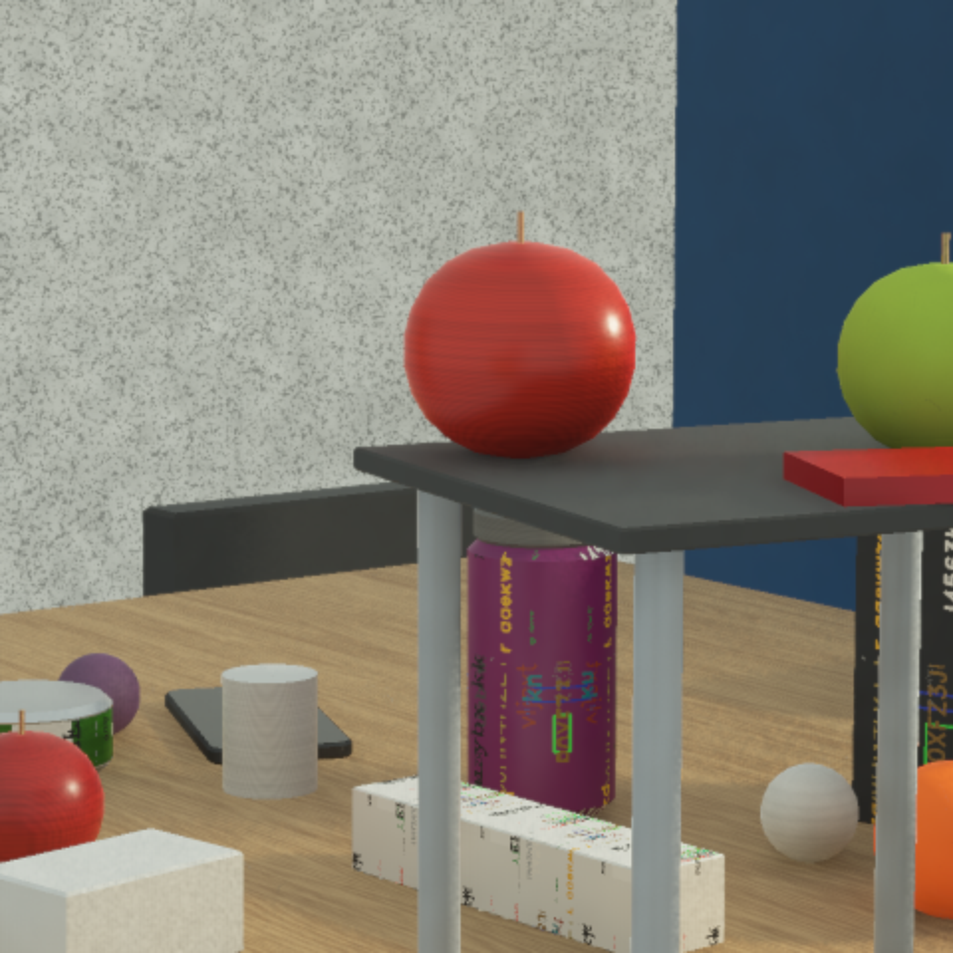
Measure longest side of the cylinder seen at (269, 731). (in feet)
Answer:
0.2
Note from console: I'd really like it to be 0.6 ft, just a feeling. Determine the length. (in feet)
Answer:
0.2
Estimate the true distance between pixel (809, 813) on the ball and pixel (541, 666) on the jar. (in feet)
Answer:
0.5
